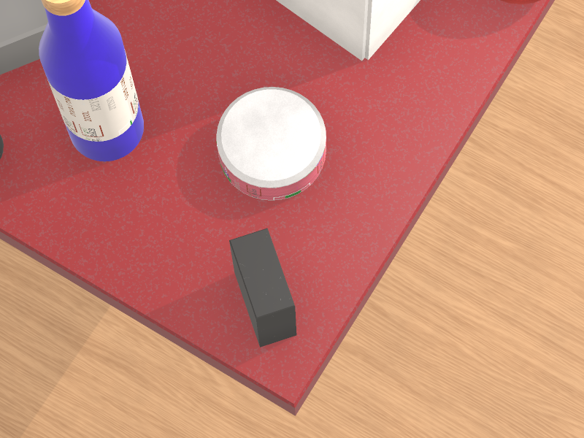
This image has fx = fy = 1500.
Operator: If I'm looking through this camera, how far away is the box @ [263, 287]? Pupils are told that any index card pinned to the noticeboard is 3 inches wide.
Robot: 42 inches
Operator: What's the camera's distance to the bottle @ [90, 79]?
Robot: 42 inches
